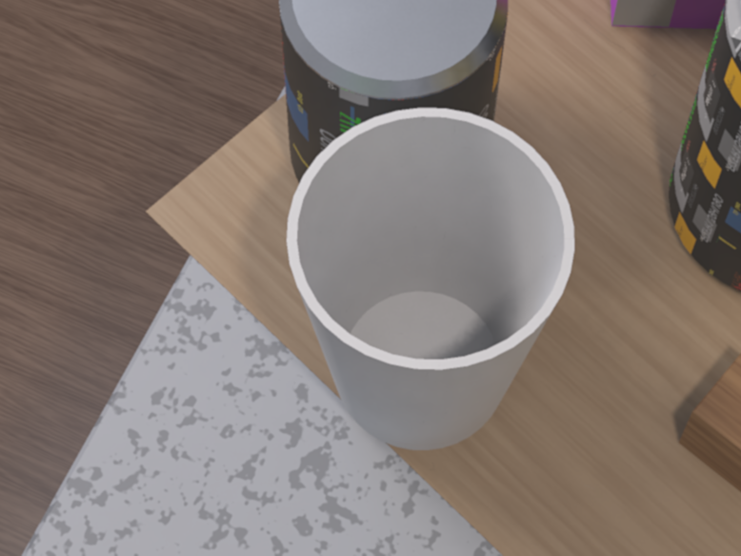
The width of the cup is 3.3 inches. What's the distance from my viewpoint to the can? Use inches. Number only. 23.8
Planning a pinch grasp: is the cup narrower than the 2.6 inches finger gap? No.
